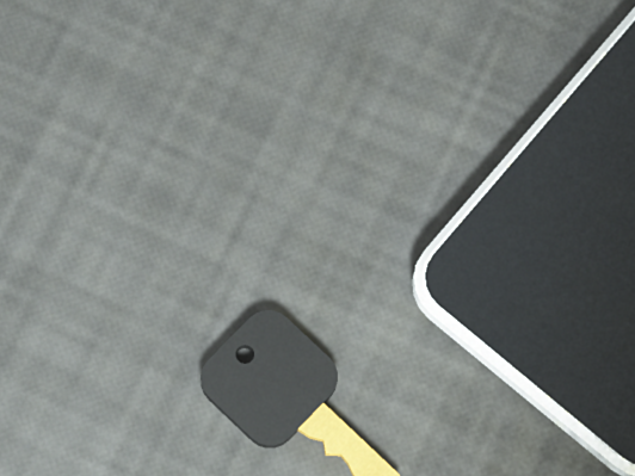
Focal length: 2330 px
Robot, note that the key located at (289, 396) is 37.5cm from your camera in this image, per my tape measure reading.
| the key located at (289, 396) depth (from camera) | 37.5cm |
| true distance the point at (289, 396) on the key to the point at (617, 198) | 6.3cm |
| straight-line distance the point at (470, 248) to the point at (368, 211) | 1.9cm |
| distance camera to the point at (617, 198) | 38.2cm |
